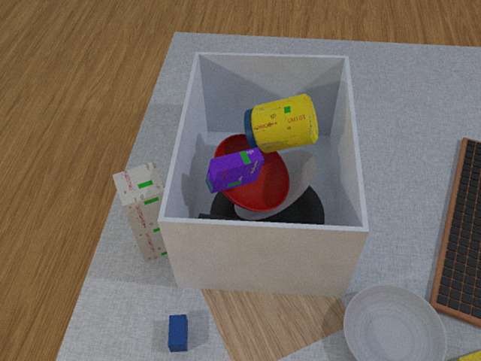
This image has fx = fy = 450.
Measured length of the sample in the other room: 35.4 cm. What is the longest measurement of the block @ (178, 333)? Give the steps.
Depth ≈ 74.4 cm
Edge pixels: (177, 314), (177, 351)
Span in pixels = 351 - 314 = 37 px
Actual span = depth · span in pixels / focal length = 74.4 · 37 / 450 = 6.1 cm
